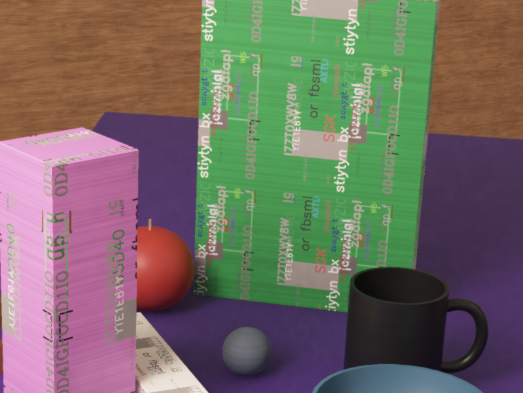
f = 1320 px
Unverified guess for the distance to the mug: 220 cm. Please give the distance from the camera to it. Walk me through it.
Real size ≈ 11.4 cm
Edge pixels: (347, 317), (486, 322)
Apparent size = sqrt((486 - 347)^2 + (322 - 317)^2) = 139 px
Distance = focal length * real size / apparent size = 1320 * 11.4 / 139 = 108.3 cm
